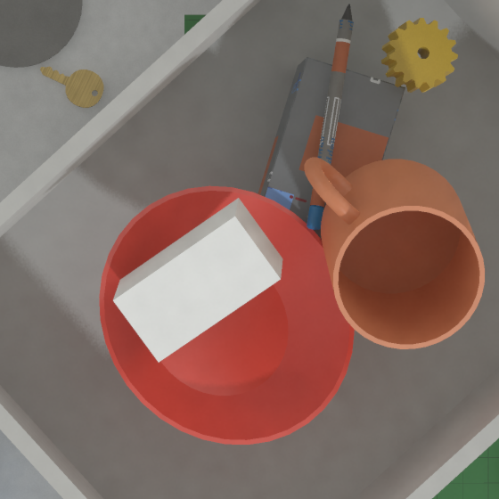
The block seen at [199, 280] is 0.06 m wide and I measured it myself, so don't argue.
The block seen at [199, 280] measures 0.06 m across.
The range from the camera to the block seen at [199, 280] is 1.8 m.
